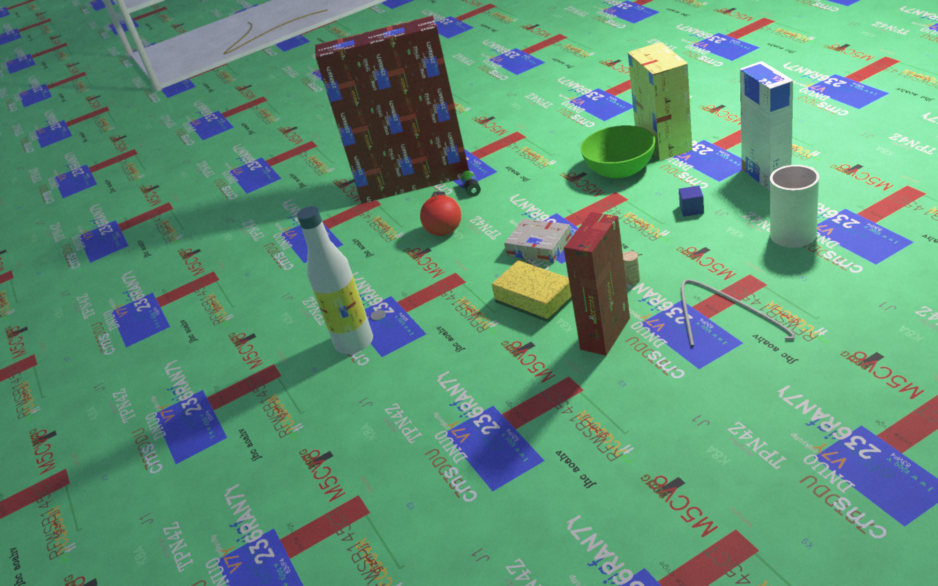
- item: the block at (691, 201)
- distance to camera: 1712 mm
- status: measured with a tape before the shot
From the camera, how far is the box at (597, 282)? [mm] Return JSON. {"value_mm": 1391}
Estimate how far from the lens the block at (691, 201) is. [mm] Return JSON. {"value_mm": 1712}
